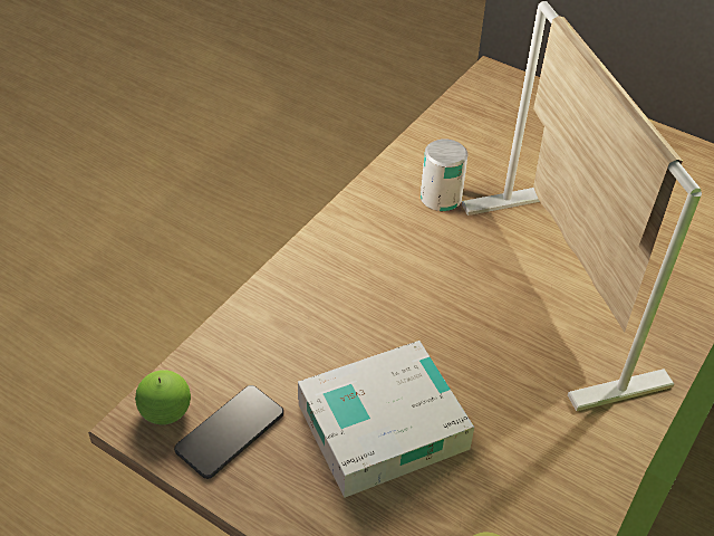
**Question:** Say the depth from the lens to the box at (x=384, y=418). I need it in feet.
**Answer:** 4.3 ft

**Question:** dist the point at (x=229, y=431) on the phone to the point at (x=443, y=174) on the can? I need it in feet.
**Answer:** 1.9 ft

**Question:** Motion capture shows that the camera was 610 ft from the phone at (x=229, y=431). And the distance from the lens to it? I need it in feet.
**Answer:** 610 ft can't be right. It looks like about 4.4 ft.

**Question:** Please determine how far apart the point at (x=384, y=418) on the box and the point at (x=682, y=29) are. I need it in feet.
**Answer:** 3.1 ft

